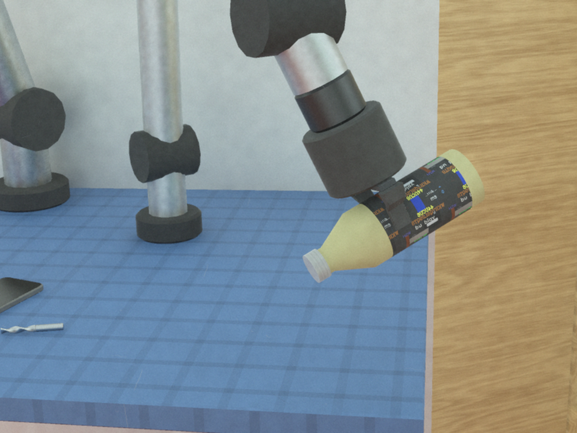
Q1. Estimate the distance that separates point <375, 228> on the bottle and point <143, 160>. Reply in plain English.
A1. Looks like 544 mm.

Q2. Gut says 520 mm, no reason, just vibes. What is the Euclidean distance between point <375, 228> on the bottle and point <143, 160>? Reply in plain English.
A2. They're about 544 mm apart.

